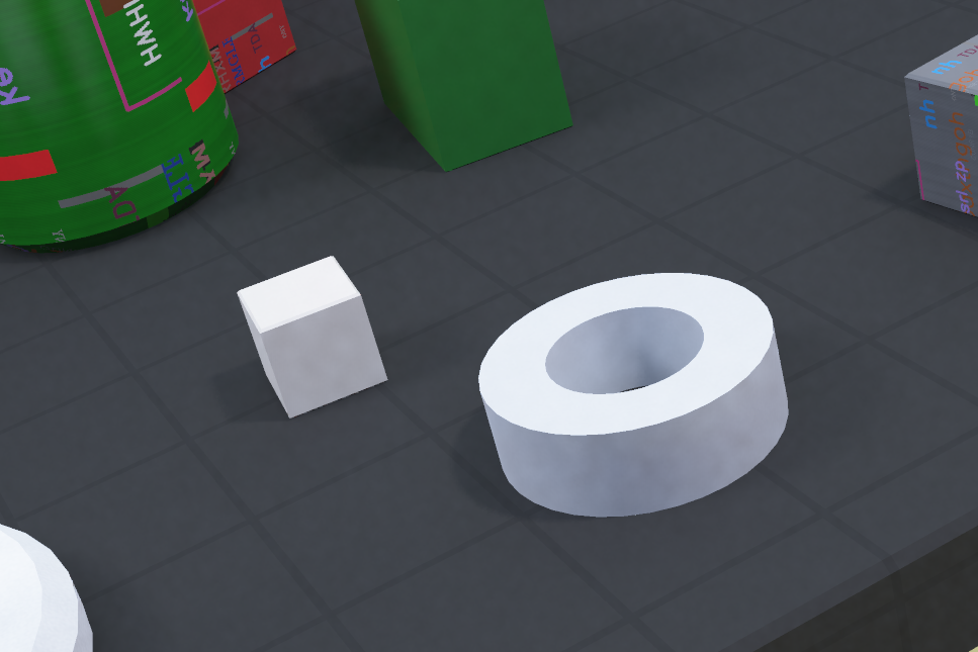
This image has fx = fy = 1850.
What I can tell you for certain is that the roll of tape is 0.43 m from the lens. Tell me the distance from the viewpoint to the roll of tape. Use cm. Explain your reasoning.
Distance from the camera = 43.0 cm (given)
There's nothing to calculate: the depth is 43.0 cm.
